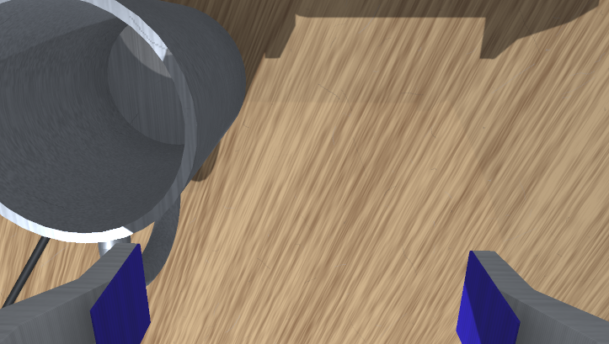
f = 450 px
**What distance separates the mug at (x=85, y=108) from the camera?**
about 7.1 inches

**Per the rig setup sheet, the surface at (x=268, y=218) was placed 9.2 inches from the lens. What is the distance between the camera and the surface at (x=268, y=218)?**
9.2 inches

